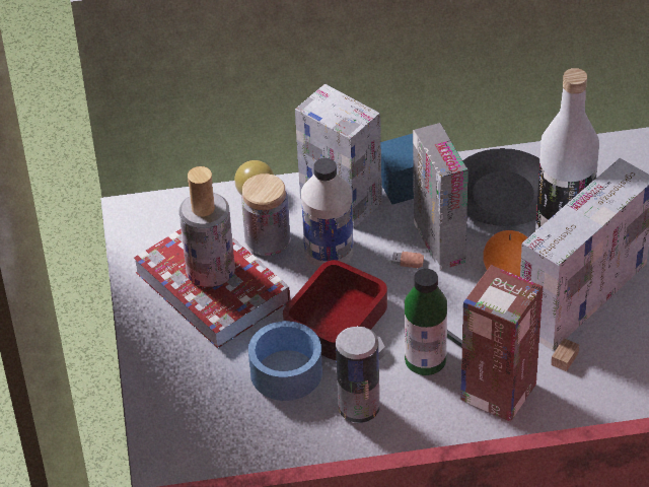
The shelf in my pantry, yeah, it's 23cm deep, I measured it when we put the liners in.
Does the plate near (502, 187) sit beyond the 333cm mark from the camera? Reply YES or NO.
NO.
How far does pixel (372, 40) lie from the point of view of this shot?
315cm.
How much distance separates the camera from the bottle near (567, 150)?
263cm.
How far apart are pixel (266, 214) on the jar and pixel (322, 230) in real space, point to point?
8cm.
